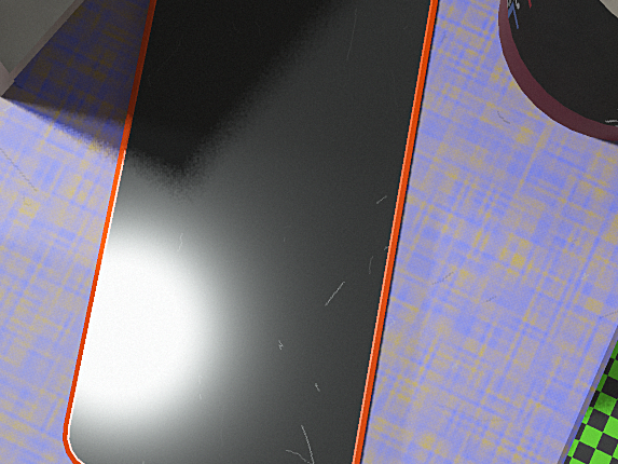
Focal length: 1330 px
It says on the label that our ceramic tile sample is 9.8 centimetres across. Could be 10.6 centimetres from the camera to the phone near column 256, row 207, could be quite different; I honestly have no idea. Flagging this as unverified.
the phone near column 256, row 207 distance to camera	34.7 centimetres
